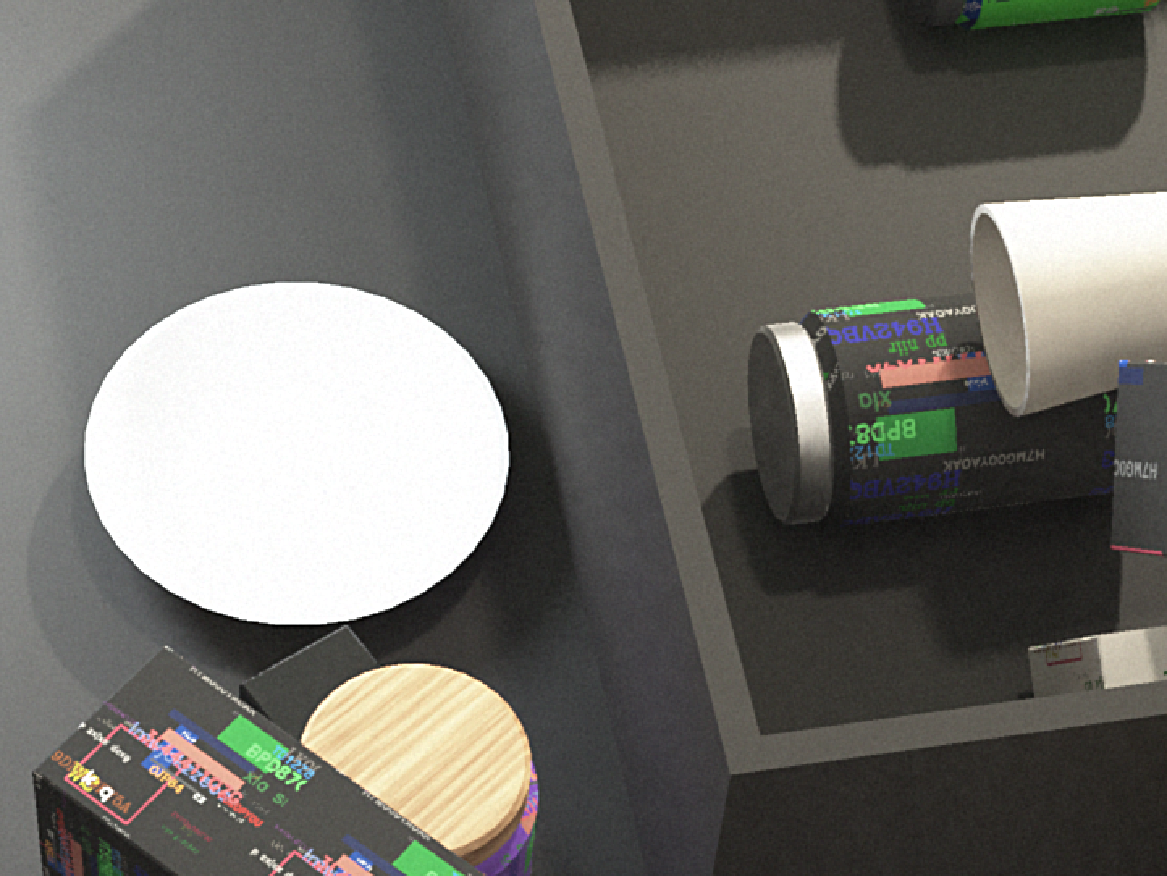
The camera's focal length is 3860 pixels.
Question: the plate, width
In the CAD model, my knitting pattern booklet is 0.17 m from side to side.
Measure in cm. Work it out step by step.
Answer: Distance from the camera ≈ 142.1 cm
Edges: (86, 453), (506, 453)
Size in pixels = 506 − 86 = 420 px
Actual size = distance from the camera × size in pixels ÷ focal length = 142.1 × 420 ÷ 3860 = 15.5 cm
